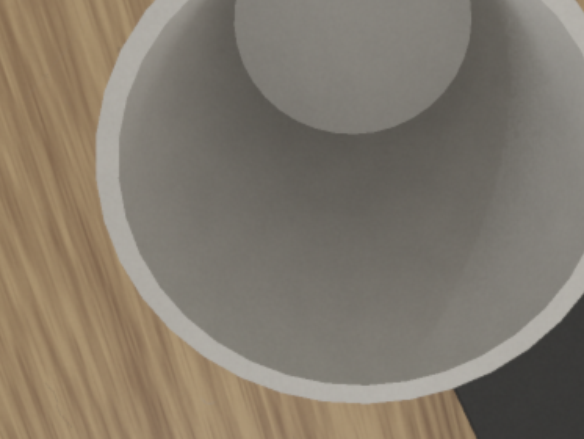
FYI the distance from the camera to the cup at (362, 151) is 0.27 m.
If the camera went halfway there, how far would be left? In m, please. Going by the figure you gave, it's 0.135 m.
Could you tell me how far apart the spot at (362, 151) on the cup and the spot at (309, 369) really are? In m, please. It comes to 0.072 m.
